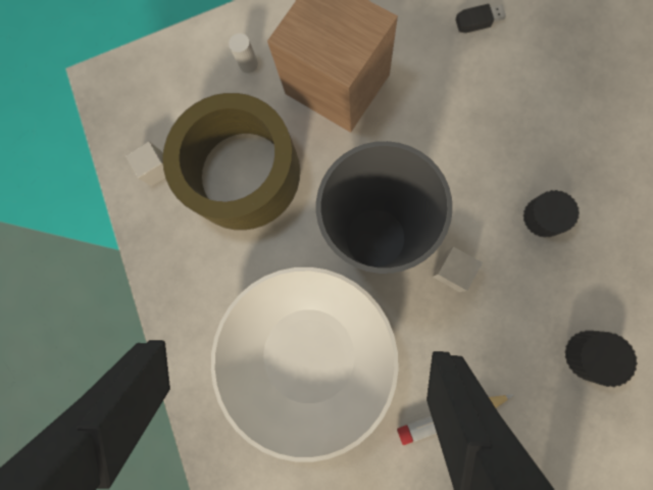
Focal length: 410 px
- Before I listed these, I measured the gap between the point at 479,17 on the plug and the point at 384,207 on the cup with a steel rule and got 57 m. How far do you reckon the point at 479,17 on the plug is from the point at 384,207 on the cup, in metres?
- About 0.191 m, going by the photo. Is 57 m a typo?
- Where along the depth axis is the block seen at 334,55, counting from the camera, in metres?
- Its depth is about 0.292 m.
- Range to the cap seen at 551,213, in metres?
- About 0.318 m.
